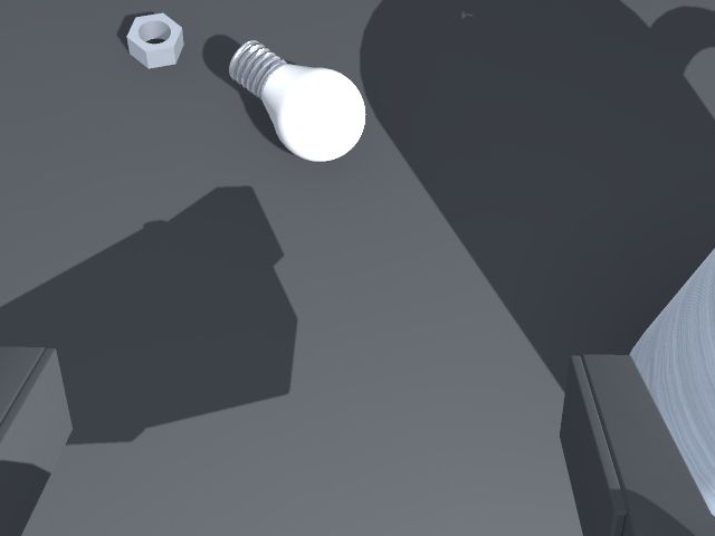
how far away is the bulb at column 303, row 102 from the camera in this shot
Around 0.218m
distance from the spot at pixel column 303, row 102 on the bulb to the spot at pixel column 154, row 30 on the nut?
Around 0.059m
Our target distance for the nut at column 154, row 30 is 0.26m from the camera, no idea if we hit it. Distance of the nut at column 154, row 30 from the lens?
Around 0.249m
